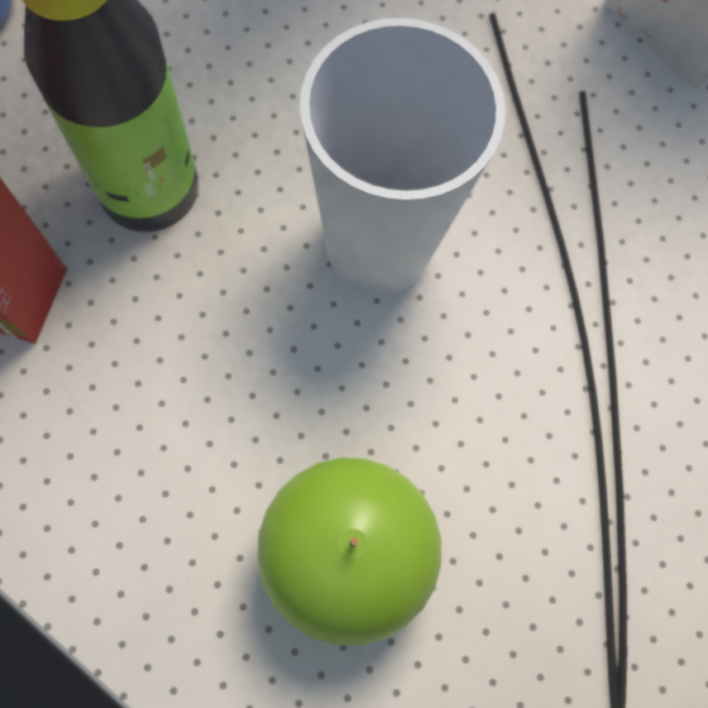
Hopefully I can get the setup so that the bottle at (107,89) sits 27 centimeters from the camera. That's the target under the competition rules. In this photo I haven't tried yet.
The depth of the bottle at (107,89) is 28.6 centimeters.
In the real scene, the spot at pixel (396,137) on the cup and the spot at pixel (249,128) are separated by 8.9 centimeters, point to point.
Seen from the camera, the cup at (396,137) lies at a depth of 34.8 centimeters.
